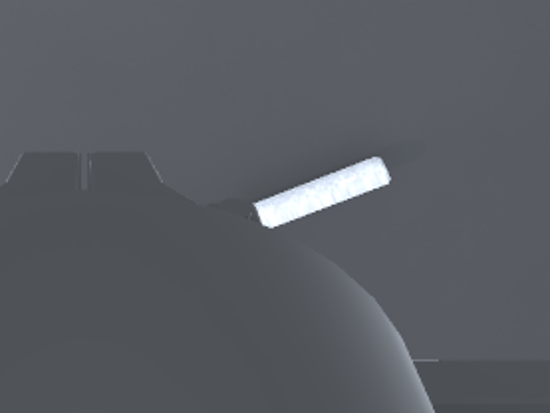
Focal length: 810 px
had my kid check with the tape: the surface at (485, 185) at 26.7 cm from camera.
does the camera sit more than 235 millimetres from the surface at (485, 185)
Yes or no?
Yes.
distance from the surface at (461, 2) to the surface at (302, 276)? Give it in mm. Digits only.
150
